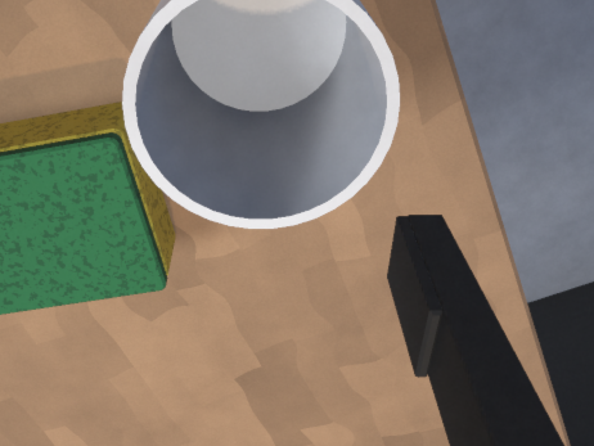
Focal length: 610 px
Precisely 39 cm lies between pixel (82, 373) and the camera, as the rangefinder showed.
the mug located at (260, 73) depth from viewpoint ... 28.3 cm
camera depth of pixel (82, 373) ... 39 cm
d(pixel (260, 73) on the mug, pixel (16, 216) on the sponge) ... 13.1 cm
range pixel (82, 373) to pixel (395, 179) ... 23.6 cm
